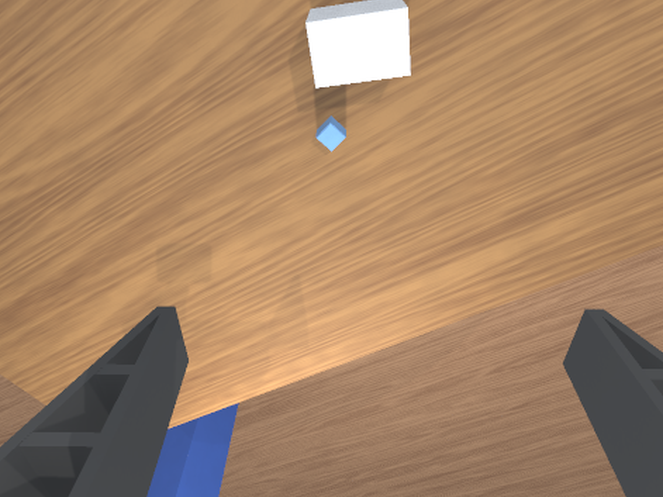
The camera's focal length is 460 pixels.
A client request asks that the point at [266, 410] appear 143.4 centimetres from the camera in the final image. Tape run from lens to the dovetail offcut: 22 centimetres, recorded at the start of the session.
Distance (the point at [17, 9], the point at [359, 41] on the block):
26.4 centimetres
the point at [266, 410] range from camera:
184.6 centimetres
